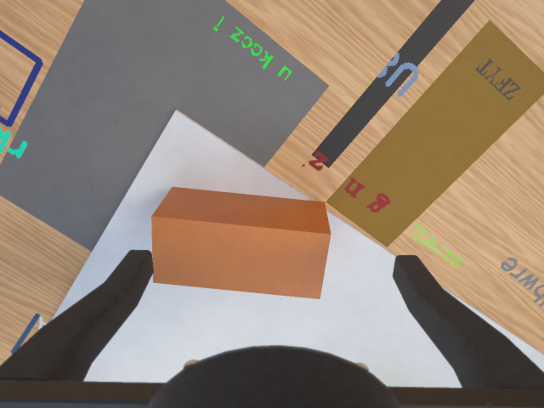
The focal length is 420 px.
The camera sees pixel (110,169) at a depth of 8.2 inches.
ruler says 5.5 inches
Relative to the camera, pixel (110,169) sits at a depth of 5.5 inches.
